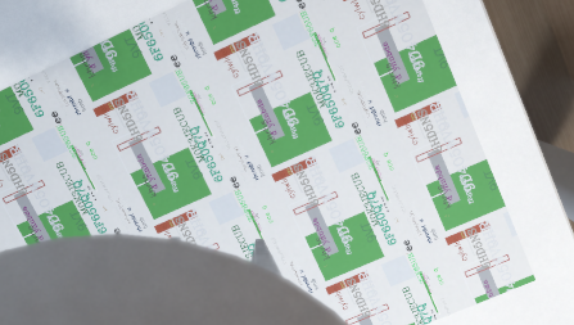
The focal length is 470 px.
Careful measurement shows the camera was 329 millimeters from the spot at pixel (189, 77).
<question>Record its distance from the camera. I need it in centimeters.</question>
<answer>32.9</answer>
